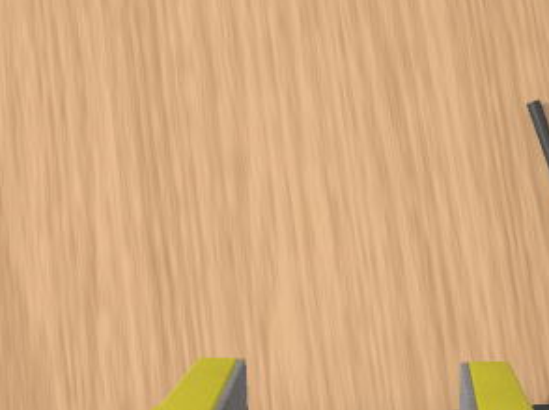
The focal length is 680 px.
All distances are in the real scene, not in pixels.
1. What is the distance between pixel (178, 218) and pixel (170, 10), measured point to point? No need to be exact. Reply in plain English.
They're about 0.07 m apart.
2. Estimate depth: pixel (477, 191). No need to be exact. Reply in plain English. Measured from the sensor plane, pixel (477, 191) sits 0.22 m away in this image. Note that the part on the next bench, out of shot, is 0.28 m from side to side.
No need to estimate: it's 0.22 m.
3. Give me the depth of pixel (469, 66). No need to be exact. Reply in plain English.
The camera is 0.22 m from pixel (469, 66).
